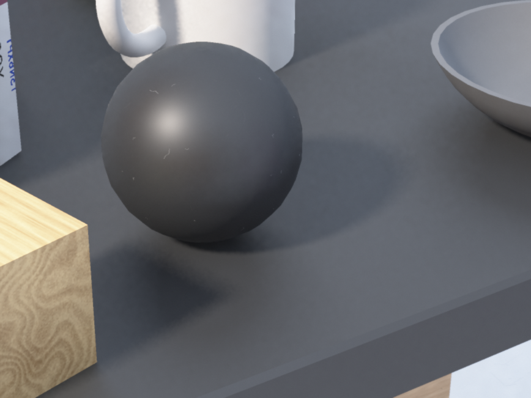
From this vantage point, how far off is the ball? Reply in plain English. Seen from the camera, the ball lies at a depth of 14.9 inches.
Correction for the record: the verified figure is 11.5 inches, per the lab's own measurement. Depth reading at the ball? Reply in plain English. The distance from the camera to the ball is 11.5 inches.
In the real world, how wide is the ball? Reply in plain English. Edge to edge, the ball spans 2 inches.
